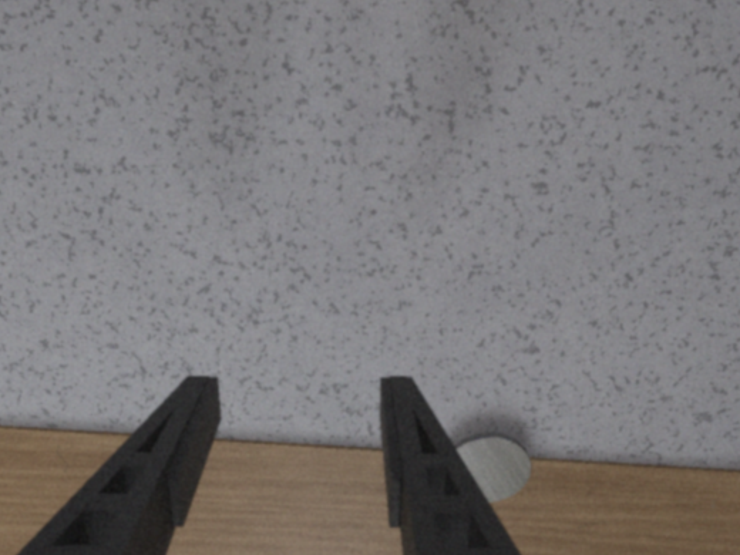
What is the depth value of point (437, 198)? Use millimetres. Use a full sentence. The camera depth at point (437, 198) is 127 mm.
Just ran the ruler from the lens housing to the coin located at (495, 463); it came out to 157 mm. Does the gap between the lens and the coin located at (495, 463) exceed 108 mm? Yes
